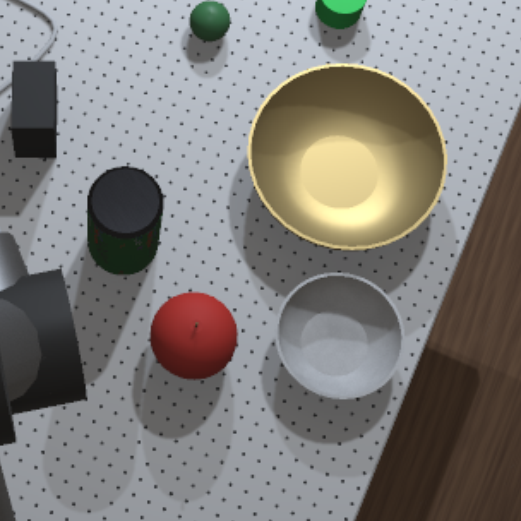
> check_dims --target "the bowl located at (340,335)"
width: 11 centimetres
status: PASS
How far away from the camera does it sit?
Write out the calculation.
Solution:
Actual size: about 11.0 cm (from the question)
Edges: (294, 290), (385, 381)
Apparent size = sqrt((385 - 294)^2 + (381 - 290)^2) = 129 px
Focal length: about 1480 px
Depth = focal length * actual size / apparent size = 1480 * 11.0 / 129 = 126.2 cm
